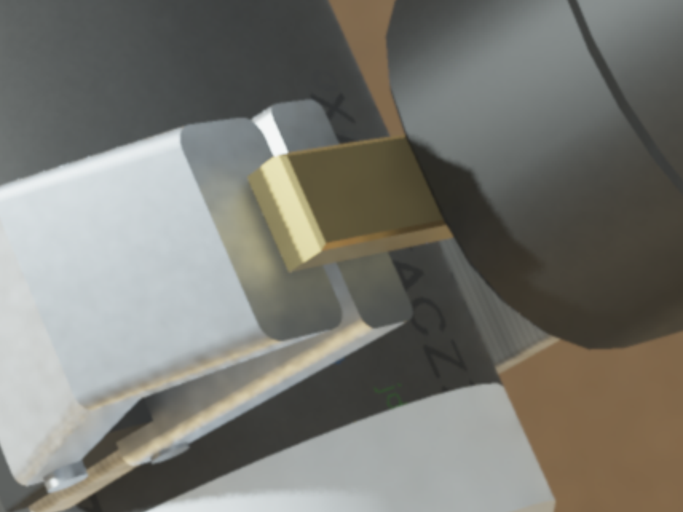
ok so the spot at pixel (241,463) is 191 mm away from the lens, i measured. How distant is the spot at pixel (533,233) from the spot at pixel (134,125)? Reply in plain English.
Measured in 3D, the distance from the spot at pixel (134,125) to the spot at pixel (533,233) is 48 mm.
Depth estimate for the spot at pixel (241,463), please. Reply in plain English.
The depth at the spot at pixel (241,463) is 191 mm.
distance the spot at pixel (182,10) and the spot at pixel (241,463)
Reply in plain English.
Taking depth into account, the spot at pixel (182,10) and the spot at pixel (241,463) are 42 mm apart.
